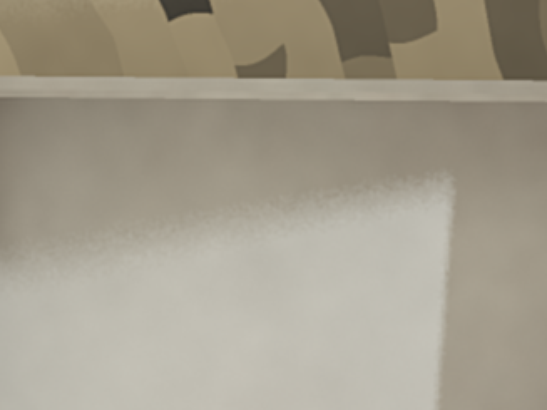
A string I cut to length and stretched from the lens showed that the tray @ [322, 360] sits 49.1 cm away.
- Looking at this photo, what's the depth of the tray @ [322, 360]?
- 49.1 cm.
